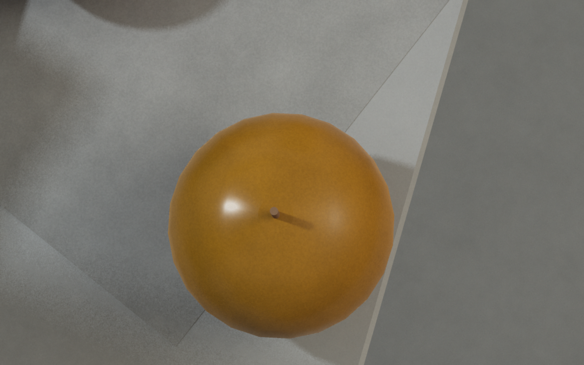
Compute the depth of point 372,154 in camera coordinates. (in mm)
431 millimeters
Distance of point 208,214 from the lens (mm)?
364 millimeters
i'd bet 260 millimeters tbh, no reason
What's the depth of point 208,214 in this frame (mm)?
364 millimeters
